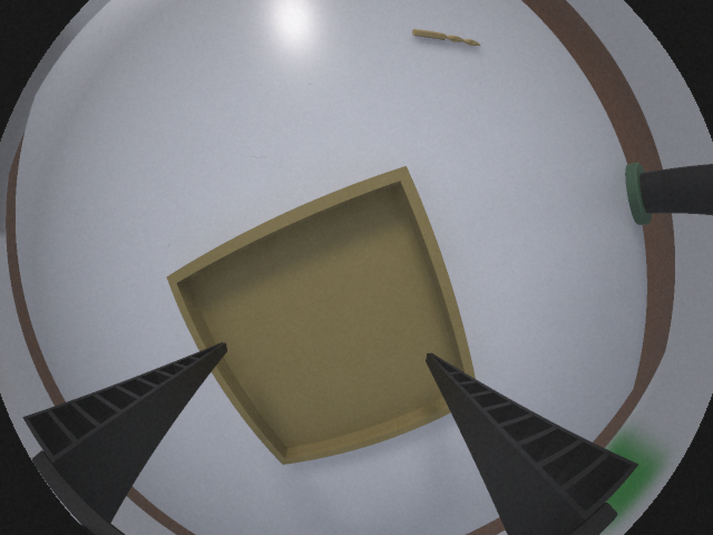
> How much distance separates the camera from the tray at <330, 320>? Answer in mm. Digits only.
134
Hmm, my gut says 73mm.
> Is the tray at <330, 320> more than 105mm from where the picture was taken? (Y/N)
Y
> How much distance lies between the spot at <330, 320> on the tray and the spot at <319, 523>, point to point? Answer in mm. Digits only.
289
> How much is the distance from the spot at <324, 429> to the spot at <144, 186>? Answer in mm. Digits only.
228
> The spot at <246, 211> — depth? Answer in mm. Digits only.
128
